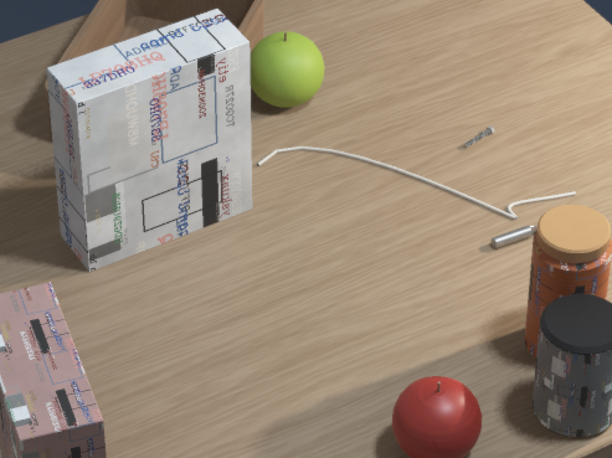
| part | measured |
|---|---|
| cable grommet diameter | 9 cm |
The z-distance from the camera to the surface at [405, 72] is 249 cm.
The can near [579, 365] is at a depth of 204 cm.
